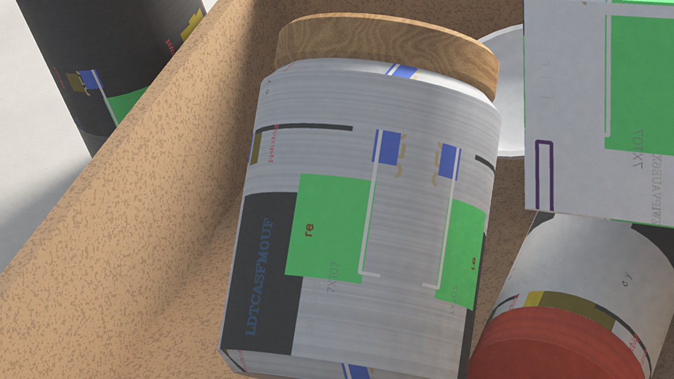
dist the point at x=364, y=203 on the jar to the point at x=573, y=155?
~6 centimeters
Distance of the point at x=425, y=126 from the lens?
~47 centimeters
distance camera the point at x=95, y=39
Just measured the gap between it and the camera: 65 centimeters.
65 centimeters
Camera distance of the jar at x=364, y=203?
~46 centimeters
